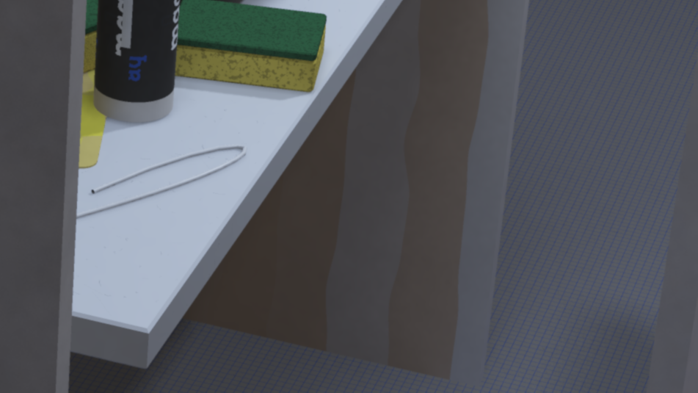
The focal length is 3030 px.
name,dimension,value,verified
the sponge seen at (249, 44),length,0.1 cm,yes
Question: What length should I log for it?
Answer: Roughly 0.1 meters. The 0.1 cm figure must have the wrong number or unit.

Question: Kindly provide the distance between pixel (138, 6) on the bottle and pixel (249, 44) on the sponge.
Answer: Roughly 0.12 meters

